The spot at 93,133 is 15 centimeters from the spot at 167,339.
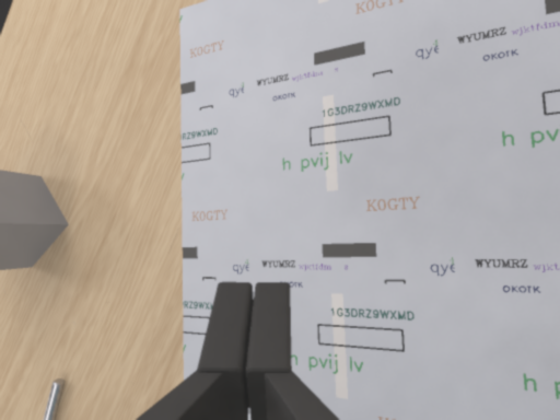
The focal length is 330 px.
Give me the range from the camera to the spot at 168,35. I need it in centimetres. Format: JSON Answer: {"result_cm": 21.5}
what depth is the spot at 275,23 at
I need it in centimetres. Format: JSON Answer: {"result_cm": 18.8}
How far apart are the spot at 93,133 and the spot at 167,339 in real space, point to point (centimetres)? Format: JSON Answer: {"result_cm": 15}
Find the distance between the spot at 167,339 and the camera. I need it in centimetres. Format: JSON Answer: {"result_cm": 20}
